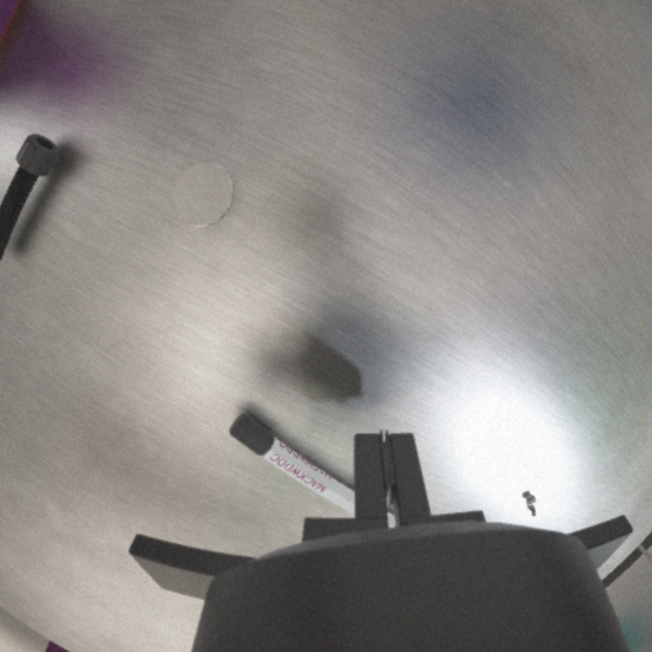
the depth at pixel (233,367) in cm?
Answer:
10.2 centimeters.
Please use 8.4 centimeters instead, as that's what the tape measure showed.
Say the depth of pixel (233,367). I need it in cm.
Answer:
8.4 centimeters.
